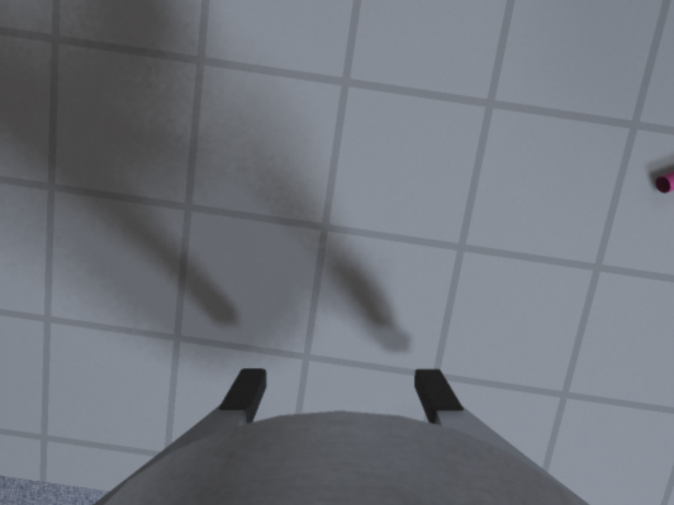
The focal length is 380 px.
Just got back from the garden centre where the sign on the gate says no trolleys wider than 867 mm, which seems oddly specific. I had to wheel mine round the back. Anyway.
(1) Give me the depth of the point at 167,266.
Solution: About 154 mm.
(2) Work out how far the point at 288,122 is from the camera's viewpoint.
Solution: About 147 mm.
